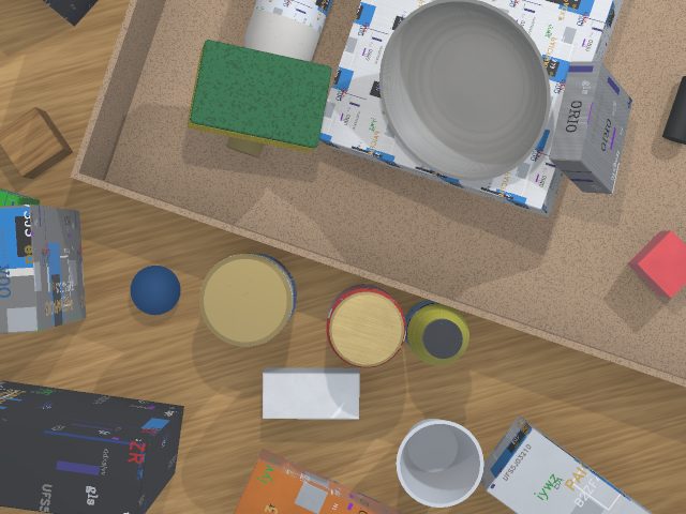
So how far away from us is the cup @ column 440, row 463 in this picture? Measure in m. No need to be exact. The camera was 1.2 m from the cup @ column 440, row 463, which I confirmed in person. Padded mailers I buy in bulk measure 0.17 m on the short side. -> 1.2 m
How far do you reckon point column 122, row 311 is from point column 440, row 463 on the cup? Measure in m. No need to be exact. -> 0.31 m
